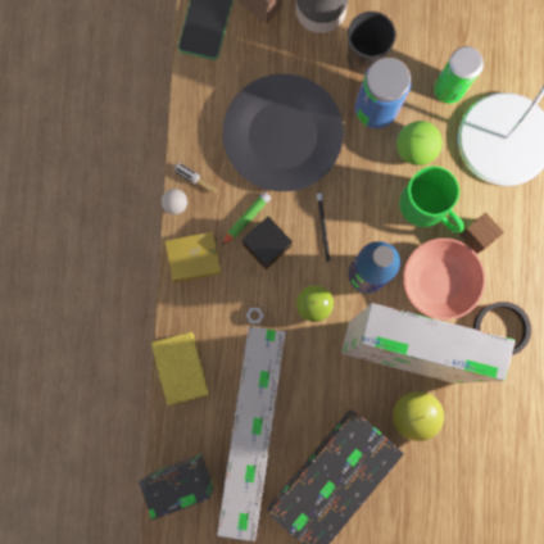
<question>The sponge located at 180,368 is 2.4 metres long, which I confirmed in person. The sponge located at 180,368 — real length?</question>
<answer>That 2.4 metres doesn't fit this picture. I'd estimate 0.1 metres.</answer>
